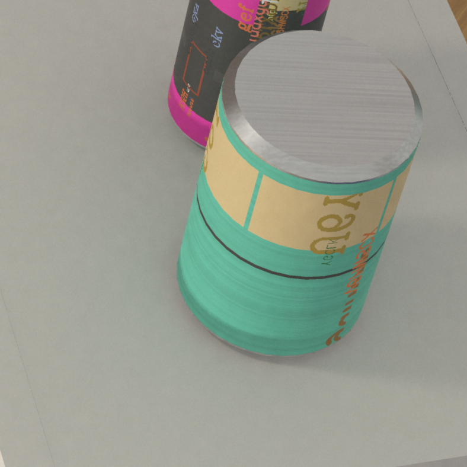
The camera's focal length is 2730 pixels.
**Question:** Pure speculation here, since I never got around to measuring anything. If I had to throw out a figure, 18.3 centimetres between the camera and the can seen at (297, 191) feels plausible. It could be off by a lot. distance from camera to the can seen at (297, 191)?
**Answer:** Around 96.4 centimetres.

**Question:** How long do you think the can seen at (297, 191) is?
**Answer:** Around 12.6 centimetres.

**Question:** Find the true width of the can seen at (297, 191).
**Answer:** Around 7.3 centimetres.

